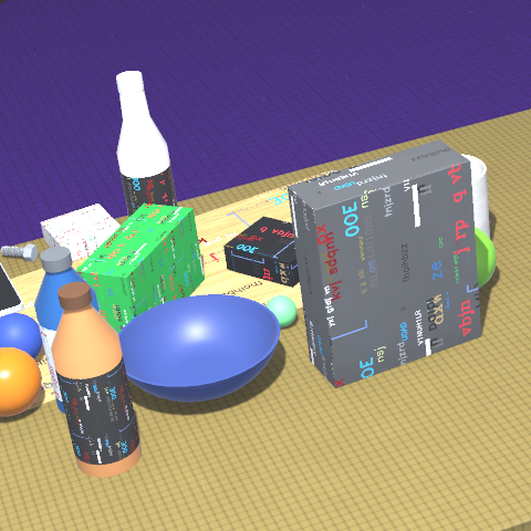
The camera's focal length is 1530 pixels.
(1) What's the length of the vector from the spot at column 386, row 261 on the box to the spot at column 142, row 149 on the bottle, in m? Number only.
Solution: 0.4
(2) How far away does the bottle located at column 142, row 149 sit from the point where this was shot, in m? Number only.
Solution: 1.8
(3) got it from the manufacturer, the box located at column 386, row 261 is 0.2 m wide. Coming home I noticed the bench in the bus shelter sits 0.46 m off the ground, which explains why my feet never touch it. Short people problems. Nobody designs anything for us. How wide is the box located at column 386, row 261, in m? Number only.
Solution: 0.2
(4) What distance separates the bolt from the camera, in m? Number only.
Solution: 2
